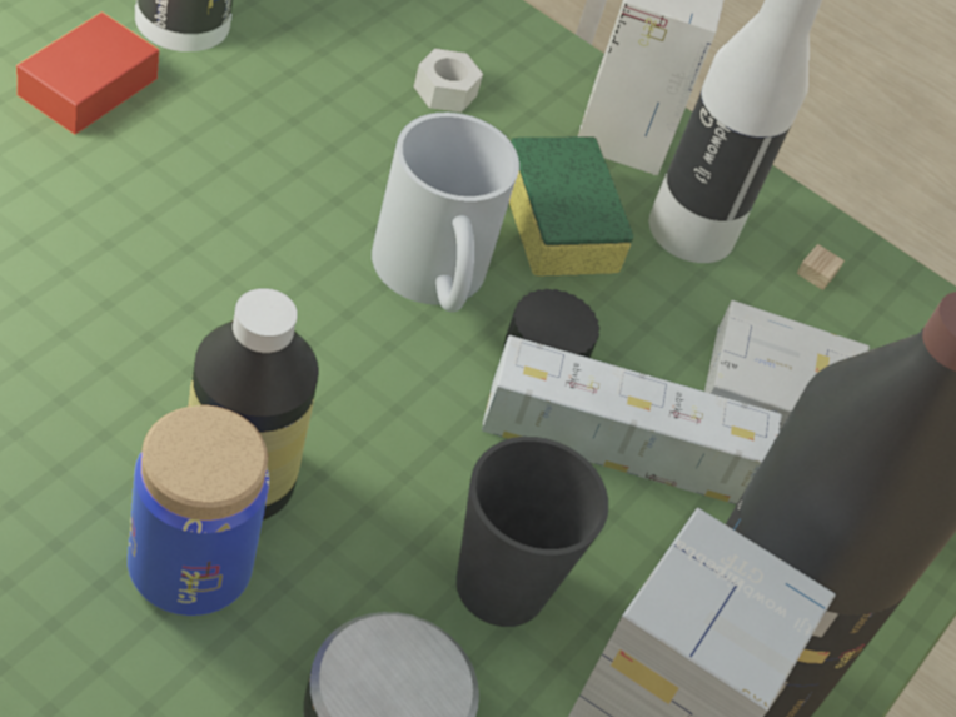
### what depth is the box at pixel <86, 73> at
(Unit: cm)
Depth: 106.2 centimeters.

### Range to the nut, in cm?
Roughly 116.5 centimeters.

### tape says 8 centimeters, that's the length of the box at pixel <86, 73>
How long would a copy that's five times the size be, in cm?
That comes to 40 centimeters.

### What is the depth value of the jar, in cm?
74.9 centimeters from the camera.

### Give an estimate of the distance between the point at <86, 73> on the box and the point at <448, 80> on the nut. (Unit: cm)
I get 24.2 centimeters.

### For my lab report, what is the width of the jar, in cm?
6 centimeters wide.

